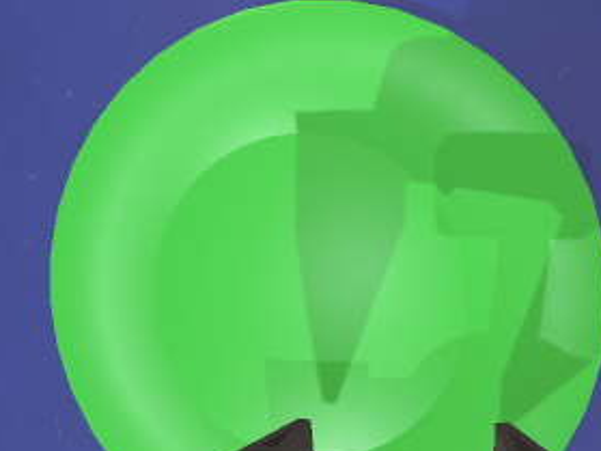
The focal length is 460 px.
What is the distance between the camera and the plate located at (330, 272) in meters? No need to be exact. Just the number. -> 0.15
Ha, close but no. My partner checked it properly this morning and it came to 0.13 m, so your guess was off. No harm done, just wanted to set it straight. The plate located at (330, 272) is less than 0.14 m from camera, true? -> Yes.
